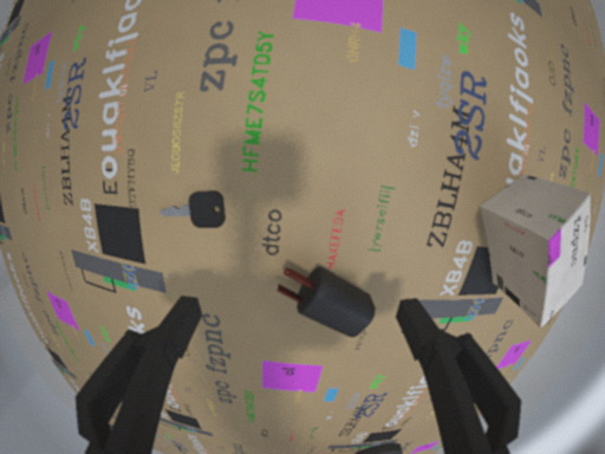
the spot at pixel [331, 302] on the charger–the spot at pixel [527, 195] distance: 15 cm.
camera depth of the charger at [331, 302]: 12.9 cm.
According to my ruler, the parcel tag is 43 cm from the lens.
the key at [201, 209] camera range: 14 cm.
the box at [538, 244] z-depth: 8.7 cm.
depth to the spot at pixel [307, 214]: 14.4 cm.
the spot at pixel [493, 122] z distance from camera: 12 cm.
